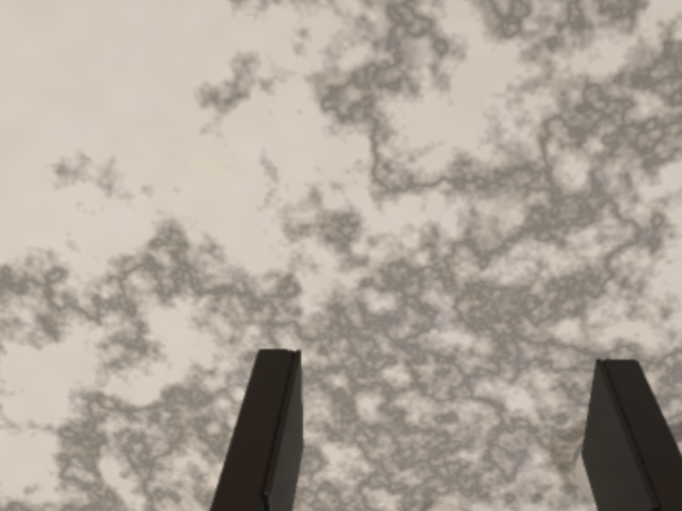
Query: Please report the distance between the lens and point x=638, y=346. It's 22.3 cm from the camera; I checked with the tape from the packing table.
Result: 22.3 cm
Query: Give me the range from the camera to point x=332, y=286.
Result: about 22.4 cm
